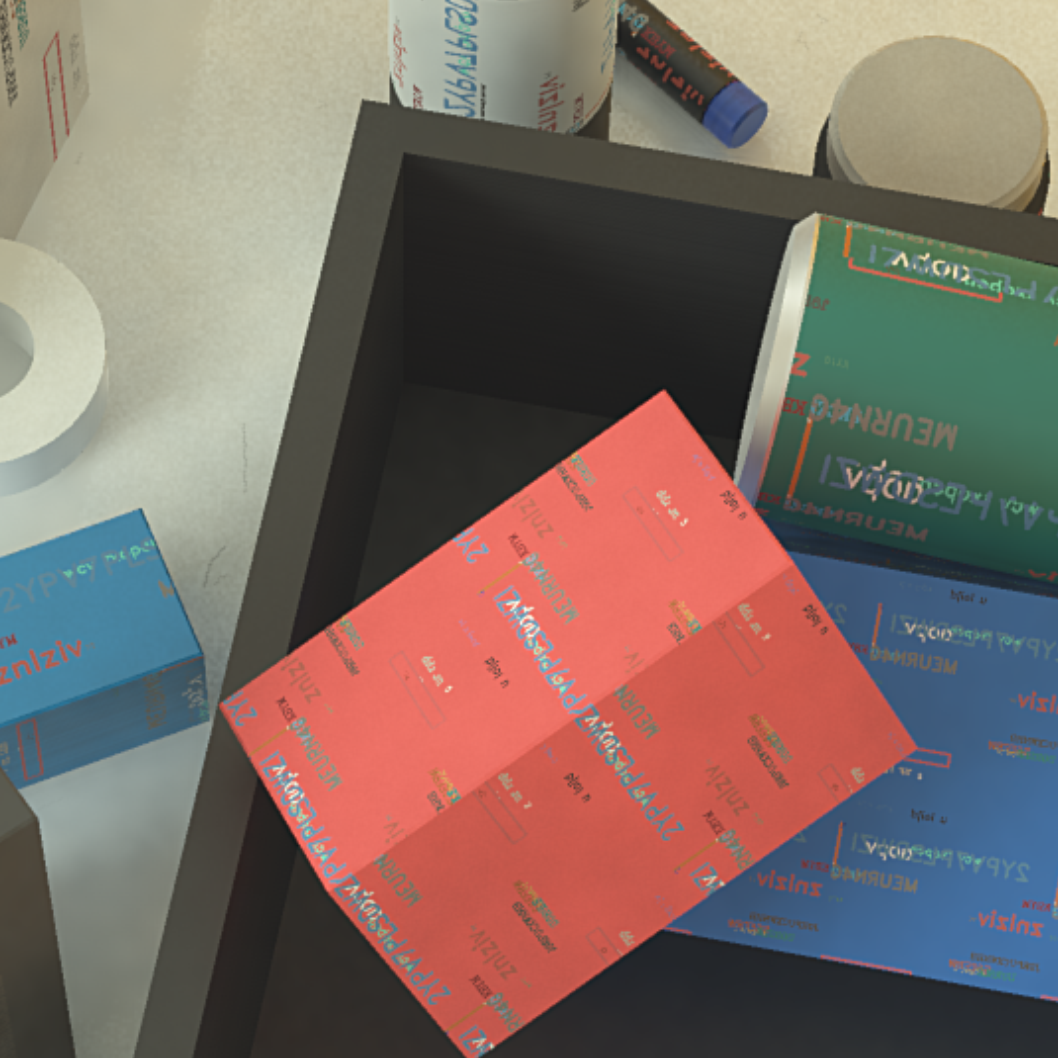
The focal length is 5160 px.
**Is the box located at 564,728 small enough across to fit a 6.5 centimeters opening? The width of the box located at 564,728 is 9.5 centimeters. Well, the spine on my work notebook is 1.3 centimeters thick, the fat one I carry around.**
Nope

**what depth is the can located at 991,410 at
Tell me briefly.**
The can located at 991,410 has a depth from the camera of 91.7 centimeters.

